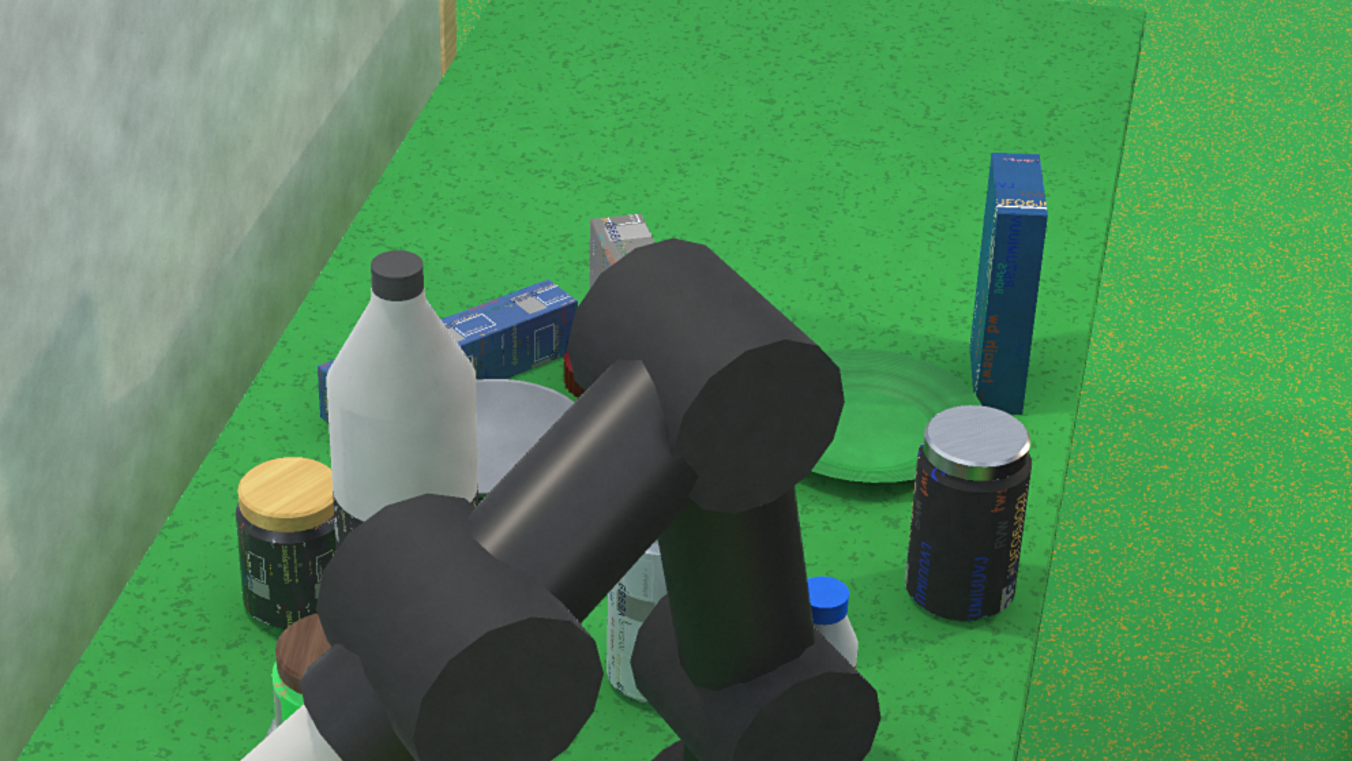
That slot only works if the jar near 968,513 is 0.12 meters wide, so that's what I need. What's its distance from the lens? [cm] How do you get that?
True size ≈ 7.2 cm
Edge pixels: (911, 506), (1024, 519)
Apparent size = sqrt((1024 - 911)^2 + (519 - 506)^2) = 114 px
Focal length ≈ 2680 px
Depth = focal length * true size / apparent size = 2680 * 7.2 / 114 = 169.3 cm
